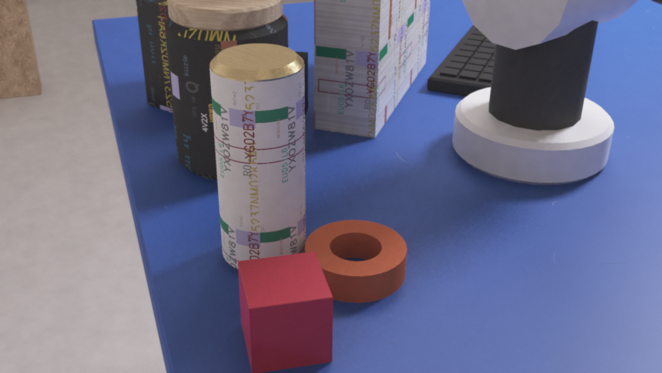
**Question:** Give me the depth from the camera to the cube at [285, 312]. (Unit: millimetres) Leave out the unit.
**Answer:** 388

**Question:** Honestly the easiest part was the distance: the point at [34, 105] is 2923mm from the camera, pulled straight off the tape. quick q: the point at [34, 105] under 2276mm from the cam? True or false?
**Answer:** false

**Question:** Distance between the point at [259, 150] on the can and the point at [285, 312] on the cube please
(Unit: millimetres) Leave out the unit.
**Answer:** 96

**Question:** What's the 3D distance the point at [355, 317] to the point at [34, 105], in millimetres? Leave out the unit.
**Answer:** 2753

